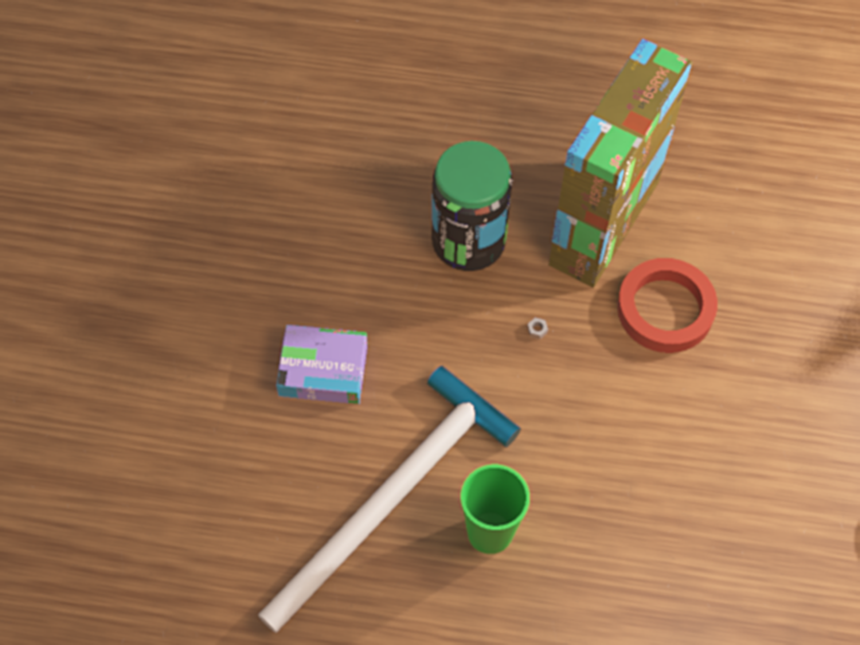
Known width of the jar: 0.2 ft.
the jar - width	0.2 ft.
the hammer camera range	3.4 ft.
